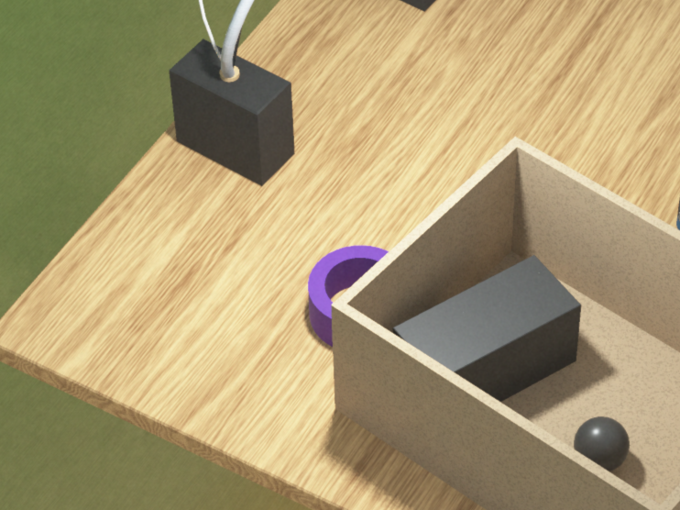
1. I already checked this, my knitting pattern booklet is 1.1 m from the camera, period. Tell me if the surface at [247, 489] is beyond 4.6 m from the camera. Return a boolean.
False
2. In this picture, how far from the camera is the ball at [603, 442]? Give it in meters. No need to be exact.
Around 2.2 m.
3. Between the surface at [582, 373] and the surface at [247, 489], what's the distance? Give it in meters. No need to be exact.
Around 0.8 m.
